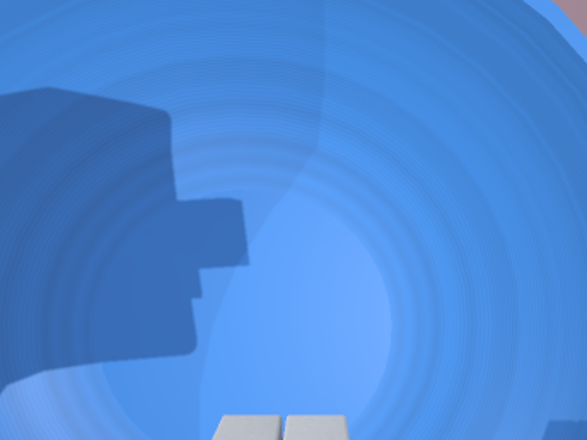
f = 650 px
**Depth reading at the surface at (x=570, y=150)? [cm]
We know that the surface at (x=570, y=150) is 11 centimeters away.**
That's given as 11 centimeters.

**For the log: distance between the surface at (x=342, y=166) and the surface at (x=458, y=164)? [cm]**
2.3 centimeters

